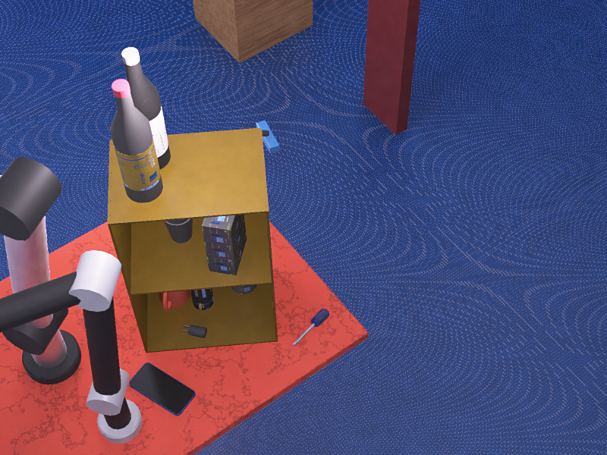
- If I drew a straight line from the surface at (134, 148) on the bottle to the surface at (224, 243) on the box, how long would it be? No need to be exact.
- Approximately 1 ft.
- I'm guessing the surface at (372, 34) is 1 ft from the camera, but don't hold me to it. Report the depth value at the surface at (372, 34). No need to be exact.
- It's about 12 ft away.
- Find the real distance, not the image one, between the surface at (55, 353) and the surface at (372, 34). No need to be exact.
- I'd say 6 ft.
